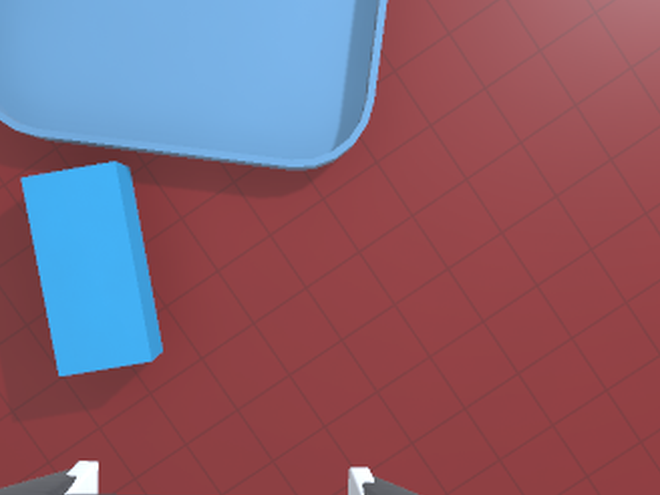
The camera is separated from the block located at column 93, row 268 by 30.4 centimeters.
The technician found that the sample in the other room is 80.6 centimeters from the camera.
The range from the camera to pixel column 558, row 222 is 34.8 centimeters.
